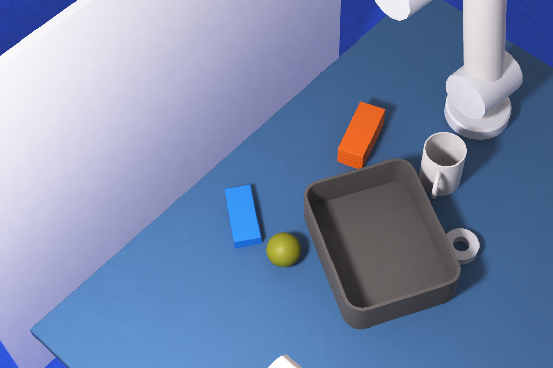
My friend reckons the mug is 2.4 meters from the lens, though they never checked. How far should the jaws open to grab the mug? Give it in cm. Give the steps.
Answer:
Distance ≈ 189.3 cm
Opposite edges: (421, 161), (462, 169)
Size in pixels = √((462 - 421)² + (169 - 161)²) = 42 px
Focal length ≈ 970 px
Physical size = distance · size in pixels / focal length = 189.3 · 42 / 970 = 8.2 cm
